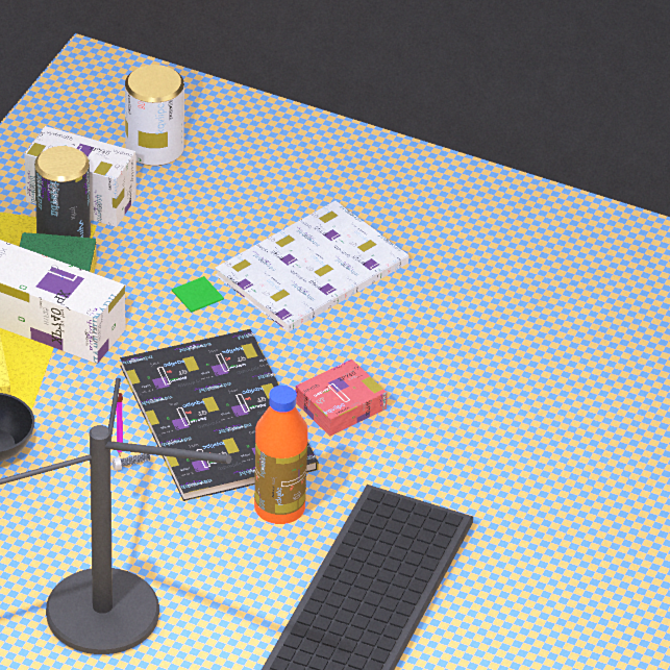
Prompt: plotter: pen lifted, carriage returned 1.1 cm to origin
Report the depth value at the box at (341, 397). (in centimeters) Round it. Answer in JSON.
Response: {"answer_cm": 445}

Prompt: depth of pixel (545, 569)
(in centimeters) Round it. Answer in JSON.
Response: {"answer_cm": 430}

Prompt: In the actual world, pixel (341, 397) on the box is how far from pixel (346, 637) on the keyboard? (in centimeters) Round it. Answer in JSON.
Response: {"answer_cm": 37}

